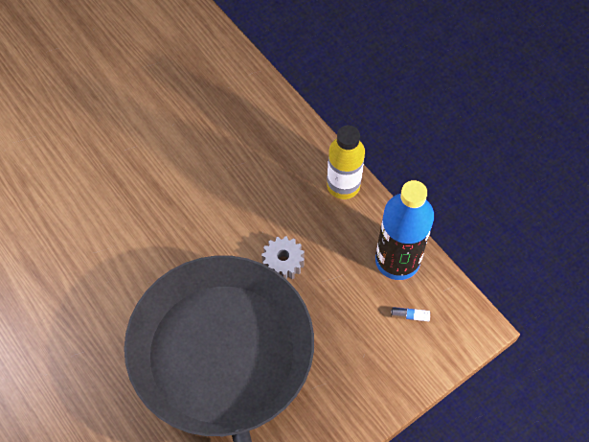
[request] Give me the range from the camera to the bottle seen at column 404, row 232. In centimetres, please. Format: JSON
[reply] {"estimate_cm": 110.8}
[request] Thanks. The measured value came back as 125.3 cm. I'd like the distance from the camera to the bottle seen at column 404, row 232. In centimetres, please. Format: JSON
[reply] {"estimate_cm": 125.3}
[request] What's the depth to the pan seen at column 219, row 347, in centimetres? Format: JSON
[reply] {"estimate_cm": 133.7}
